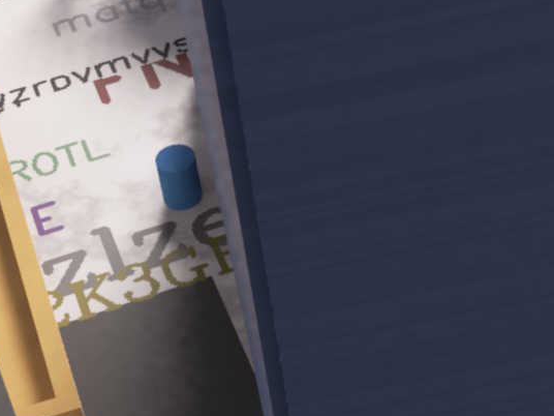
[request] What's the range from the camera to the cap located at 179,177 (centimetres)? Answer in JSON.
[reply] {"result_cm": 56.4}
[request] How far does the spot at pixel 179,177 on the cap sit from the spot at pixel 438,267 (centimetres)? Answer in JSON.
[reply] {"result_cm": 24.3}
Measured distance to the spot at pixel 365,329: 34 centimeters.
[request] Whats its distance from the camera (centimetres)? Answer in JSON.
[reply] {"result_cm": 34}
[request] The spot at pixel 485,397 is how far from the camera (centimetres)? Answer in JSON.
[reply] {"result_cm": 36.2}
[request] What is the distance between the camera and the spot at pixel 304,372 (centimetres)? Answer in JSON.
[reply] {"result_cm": 34.6}
